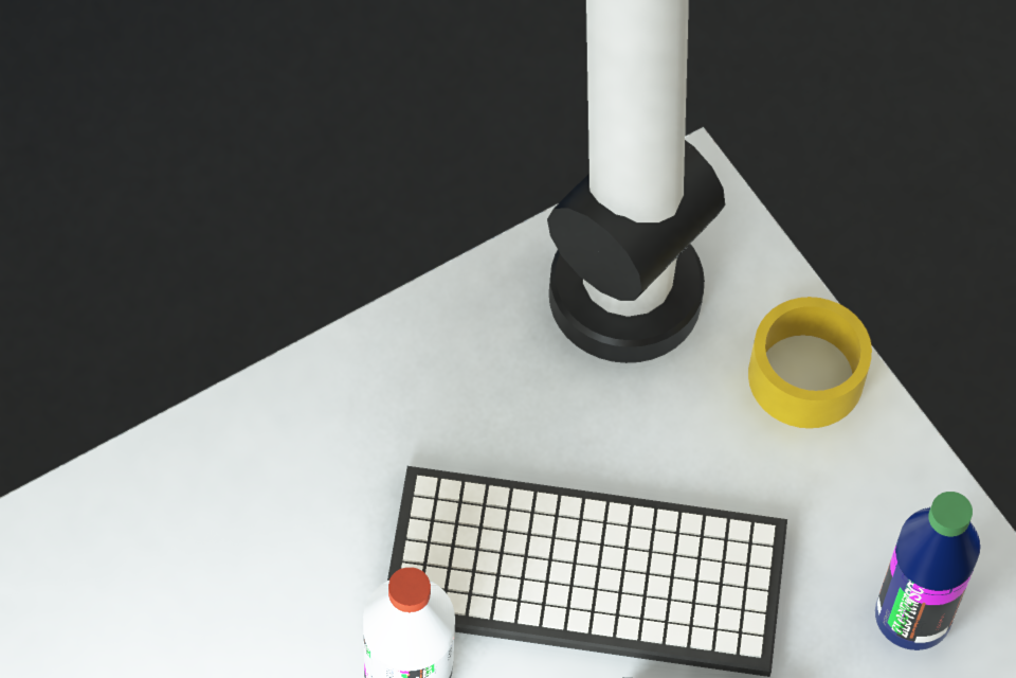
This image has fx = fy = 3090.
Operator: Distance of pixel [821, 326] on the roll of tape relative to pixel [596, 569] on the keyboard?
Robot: 28 cm
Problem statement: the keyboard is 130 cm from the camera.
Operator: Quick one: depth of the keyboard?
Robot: 130 cm
